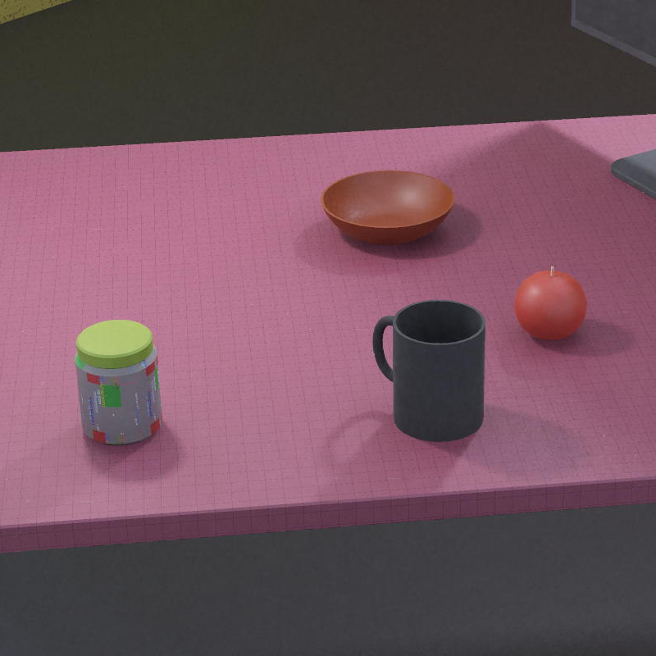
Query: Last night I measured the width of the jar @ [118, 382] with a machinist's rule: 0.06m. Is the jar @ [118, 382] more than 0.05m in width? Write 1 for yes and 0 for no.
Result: 1
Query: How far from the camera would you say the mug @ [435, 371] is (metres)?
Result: About 1.35m
